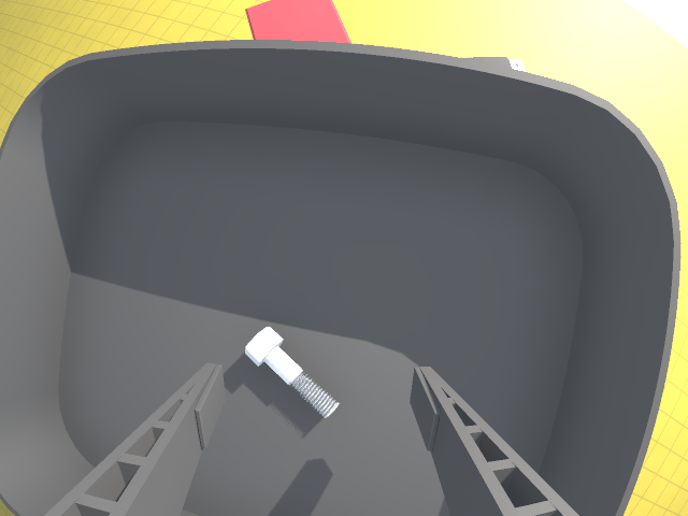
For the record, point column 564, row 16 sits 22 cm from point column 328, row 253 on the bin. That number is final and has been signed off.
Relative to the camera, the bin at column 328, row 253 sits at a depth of 19 cm.
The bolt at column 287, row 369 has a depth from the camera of 17 cm.
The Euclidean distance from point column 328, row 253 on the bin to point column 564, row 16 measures 22 cm.
